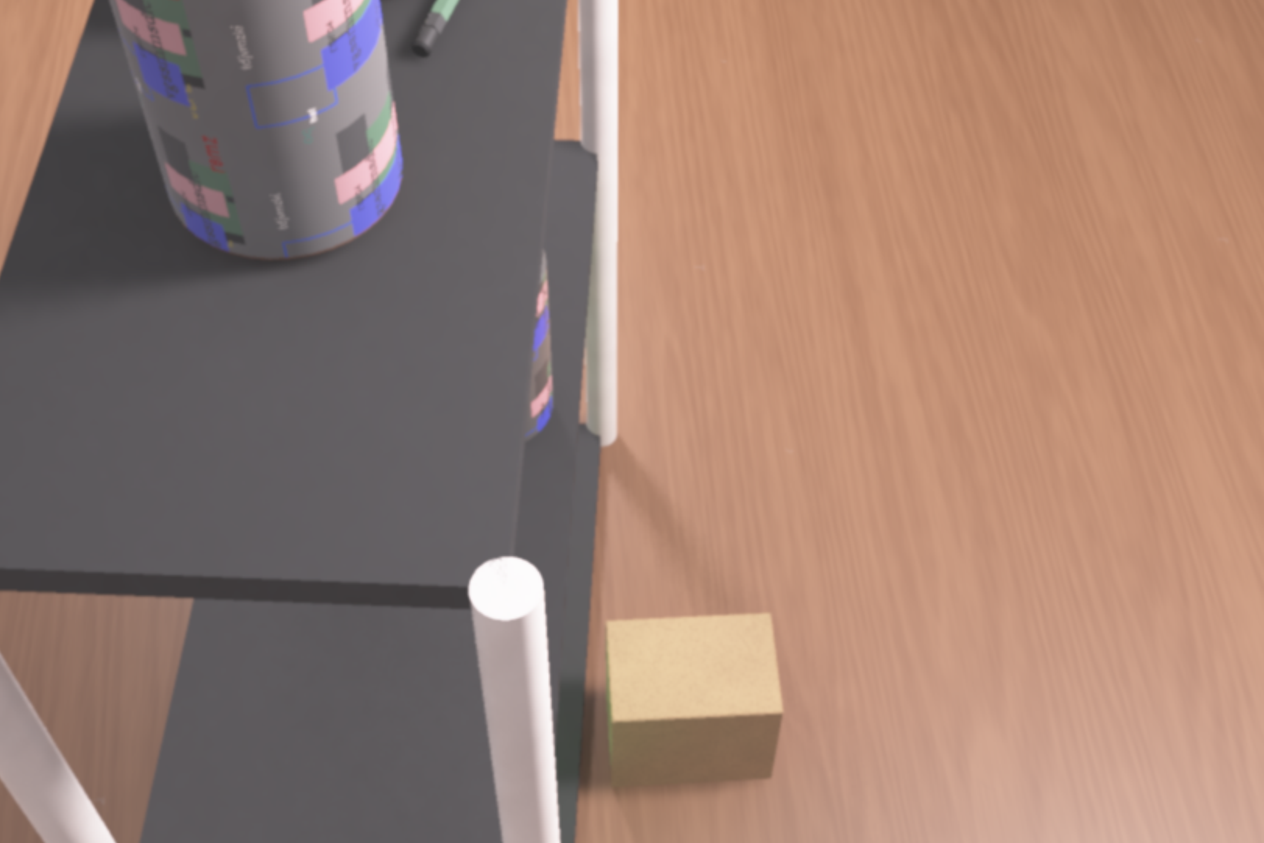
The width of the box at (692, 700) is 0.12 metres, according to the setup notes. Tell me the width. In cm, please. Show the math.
Actual span ≈ 12.0 cm (given)
No estimate is needed, so the answer is 12.0 cm.
